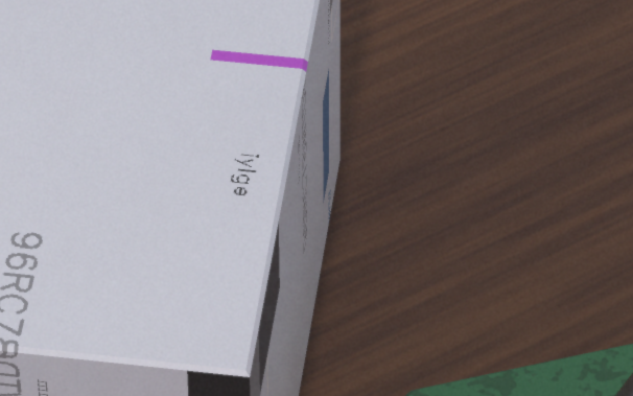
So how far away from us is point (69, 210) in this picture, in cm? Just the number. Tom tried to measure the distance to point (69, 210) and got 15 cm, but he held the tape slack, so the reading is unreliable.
77.9

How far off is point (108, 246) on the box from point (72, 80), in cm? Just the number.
4.1

